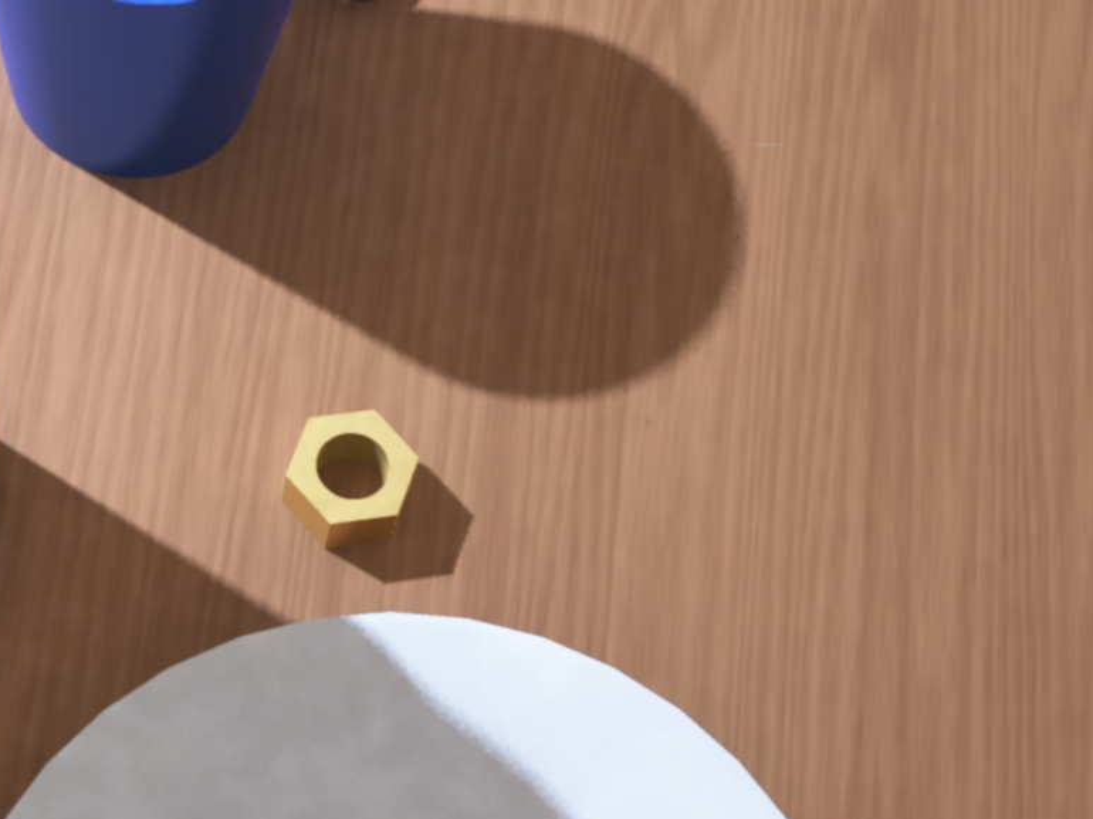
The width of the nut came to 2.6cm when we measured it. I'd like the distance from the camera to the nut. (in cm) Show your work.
Actual size = 2.6 cm (your figure)
Edge pixels: (292, 457), (404, 499)
Size in pixels = √((404 − 292)² + (499 − 457)²) = 120 px
Focal length ≈ 2830 px
Depth = focal length × actual size / size in pixels = 2830 × 2.6 / 120 = 61.3 cm
